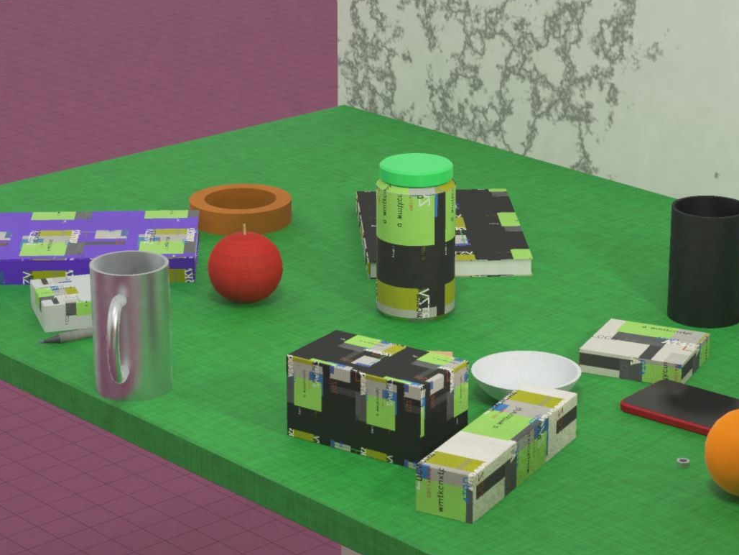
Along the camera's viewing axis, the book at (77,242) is 2.3 metres out.
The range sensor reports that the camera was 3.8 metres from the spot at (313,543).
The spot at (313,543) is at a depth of 3.8 metres.
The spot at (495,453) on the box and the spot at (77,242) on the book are 0.7 metres apart.
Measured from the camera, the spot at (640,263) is 2.5 metres away.
